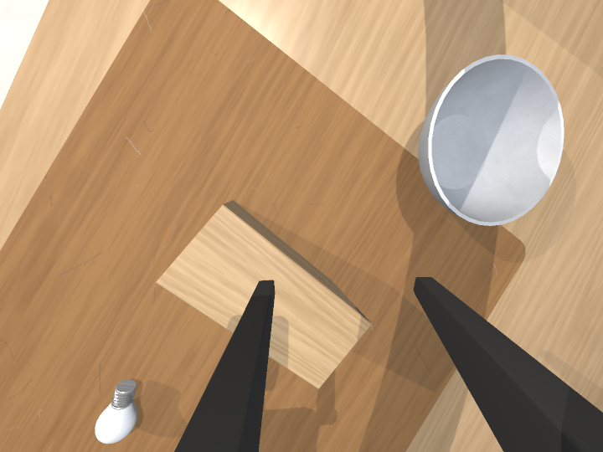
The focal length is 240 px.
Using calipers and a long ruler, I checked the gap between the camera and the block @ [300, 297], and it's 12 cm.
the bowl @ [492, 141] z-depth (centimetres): 20
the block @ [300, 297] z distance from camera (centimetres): 12
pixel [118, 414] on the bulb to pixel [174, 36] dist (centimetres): 24
